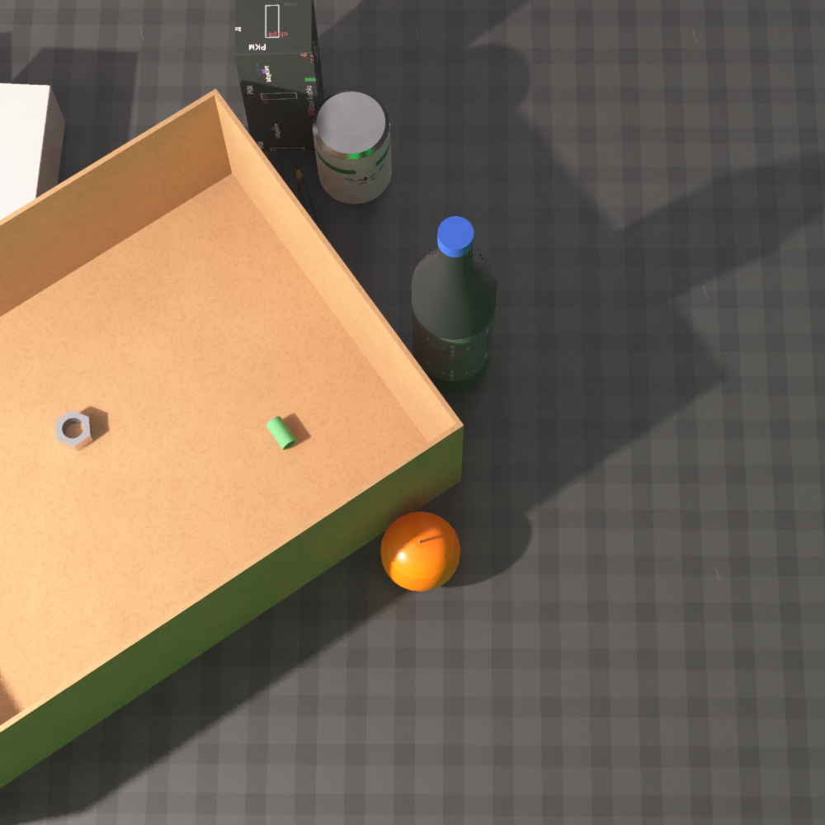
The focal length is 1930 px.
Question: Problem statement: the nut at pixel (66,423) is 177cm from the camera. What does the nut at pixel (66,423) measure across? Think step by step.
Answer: Depth = 177.0 cm (as stated)
Endpoints: (56, 432), (91, 429)
Size in the image = √((91 - 56)² + (432 - 429)²) = 35 px
Actual size = depth × size in the image / focal length = 177.0 × 35 / 1930 = 3.2 cm
